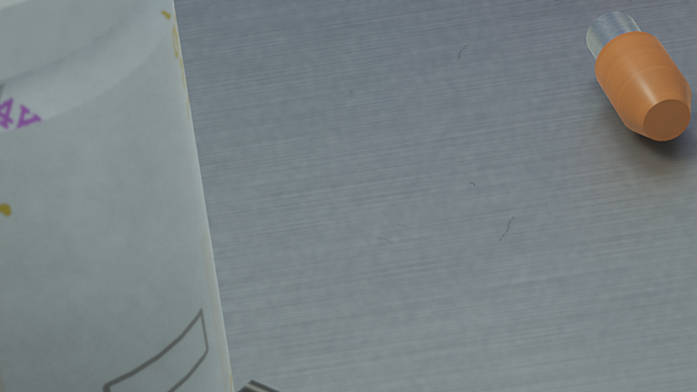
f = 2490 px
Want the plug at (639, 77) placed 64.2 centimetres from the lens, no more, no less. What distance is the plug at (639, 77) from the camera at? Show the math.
Real size ≈ 1.5 cm
Edges: (608, 96), (669, 55)
Size in pixels = √((669 - 608)² + (96 - 55)²) = 73 px
Depth = focal length · real size / size in pixels = 2490 · 1.5 / 73 = 51.2 cm
